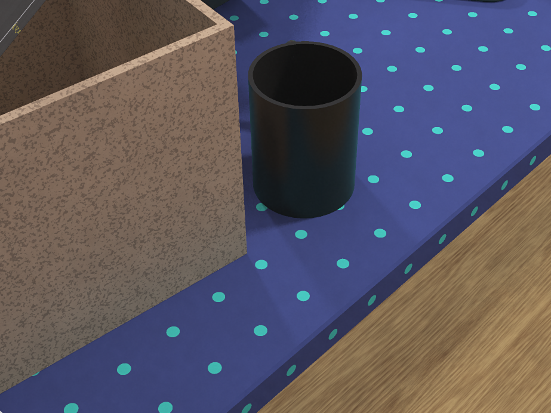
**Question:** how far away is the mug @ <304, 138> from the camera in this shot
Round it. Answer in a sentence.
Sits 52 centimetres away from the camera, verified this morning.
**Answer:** The range from the camera to the mug @ <304, 138> is 52 centimetres.

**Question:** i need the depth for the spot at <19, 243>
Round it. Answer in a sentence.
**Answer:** The camera sees the spot at <19, 243> at a depth of 42 centimetres.

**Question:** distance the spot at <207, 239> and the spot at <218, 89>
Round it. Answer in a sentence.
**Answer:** The spot at <207, 239> and the spot at <218, 89> are 11 centimetres apart.

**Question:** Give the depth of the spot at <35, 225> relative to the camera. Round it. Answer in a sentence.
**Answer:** Relative to the camera, the spot at <35, 225> sits at a depth of 42 centimetres.

